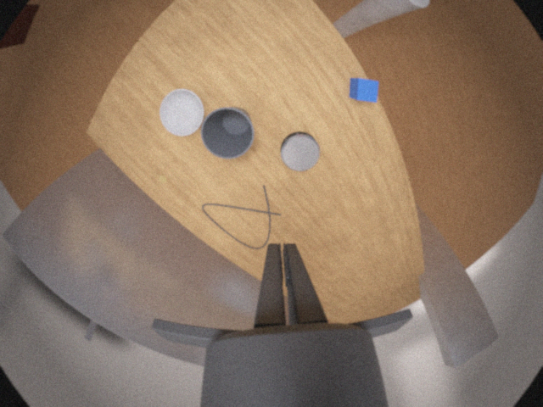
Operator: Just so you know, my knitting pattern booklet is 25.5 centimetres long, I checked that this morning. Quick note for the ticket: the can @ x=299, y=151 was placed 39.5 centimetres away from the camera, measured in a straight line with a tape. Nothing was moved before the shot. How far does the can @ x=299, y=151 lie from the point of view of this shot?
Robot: 39.5 centimetres
